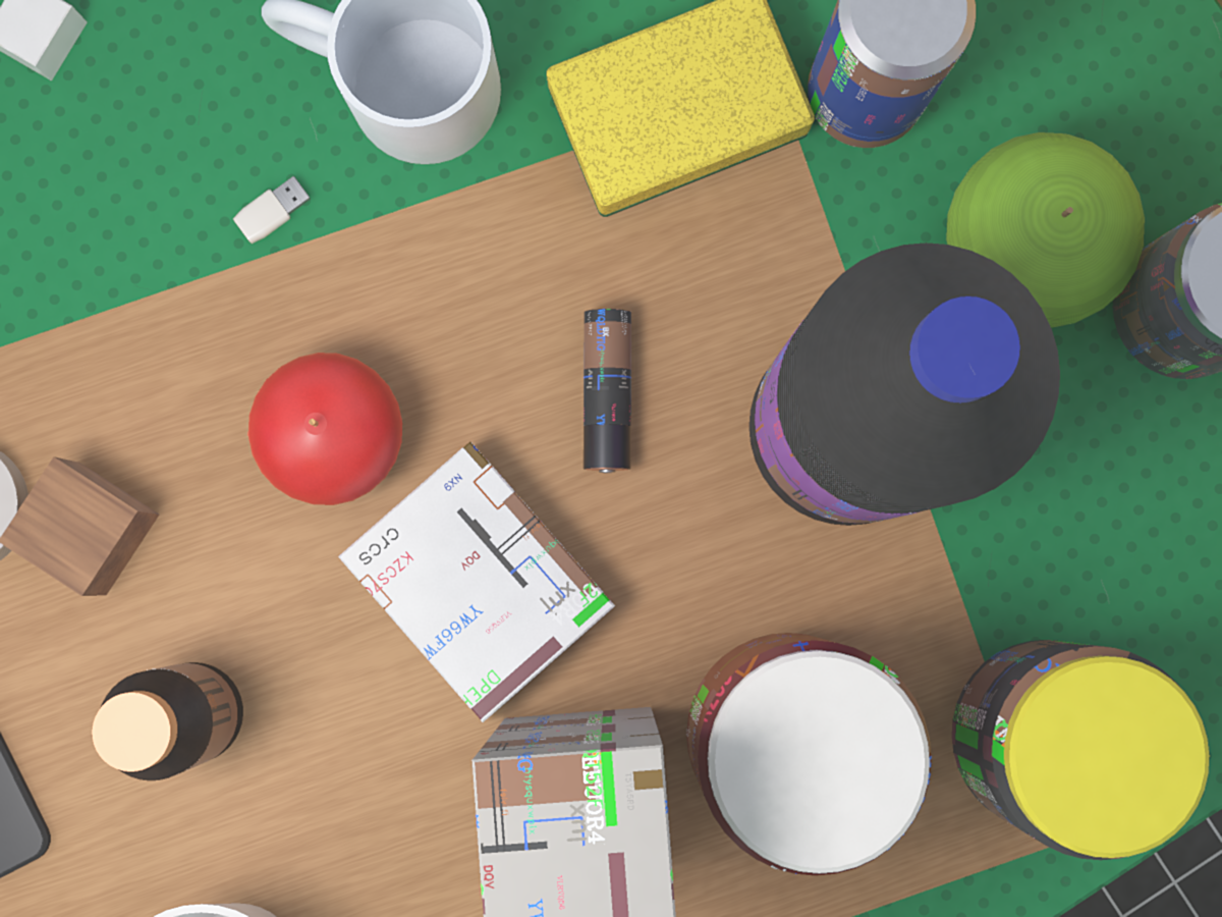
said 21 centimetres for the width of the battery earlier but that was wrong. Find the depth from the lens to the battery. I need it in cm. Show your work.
Real span ≈ 2.0 cm
Edges: (584, 390), (630, 390)
Apparent span = 630 − 584 = 46 px
Focal length ≈ 2050 px
Depth = focal length × real span ÷ apparent span = 2050 × 2.0 ÷ 46 = 89.1 cm
